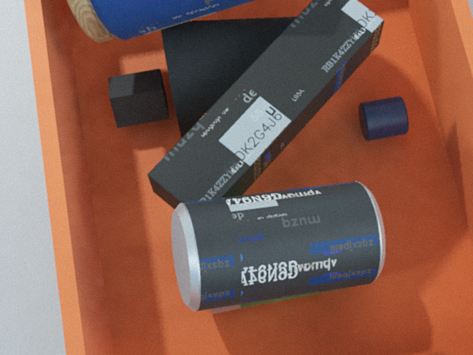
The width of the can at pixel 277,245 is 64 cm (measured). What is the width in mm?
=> I think there's been a mix-up: it looks like 64mm, not 64 cm.
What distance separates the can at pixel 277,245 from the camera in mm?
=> 557mm
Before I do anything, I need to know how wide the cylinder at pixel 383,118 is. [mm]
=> 37mm
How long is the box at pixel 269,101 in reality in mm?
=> 192mm
